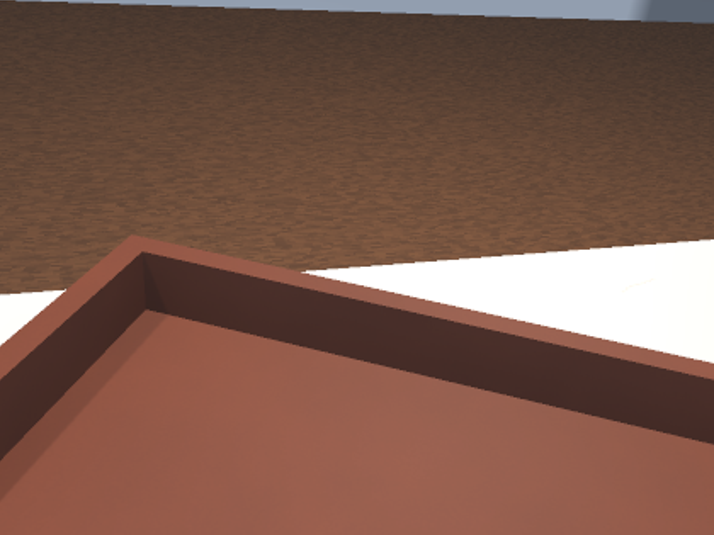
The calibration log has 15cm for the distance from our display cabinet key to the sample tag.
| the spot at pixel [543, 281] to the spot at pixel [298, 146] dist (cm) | 242.9 |
